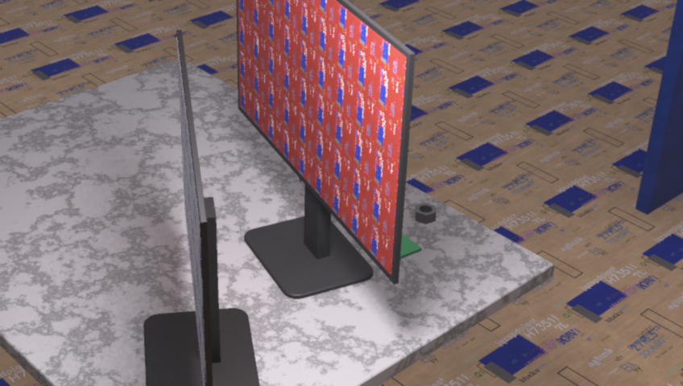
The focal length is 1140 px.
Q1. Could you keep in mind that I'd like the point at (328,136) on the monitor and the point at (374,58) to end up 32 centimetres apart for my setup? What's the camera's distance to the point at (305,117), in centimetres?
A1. 190 centimetres.

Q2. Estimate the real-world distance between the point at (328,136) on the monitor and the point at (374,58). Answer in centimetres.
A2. 24 centimetres.

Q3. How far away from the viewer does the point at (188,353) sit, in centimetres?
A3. 179 centimetres.

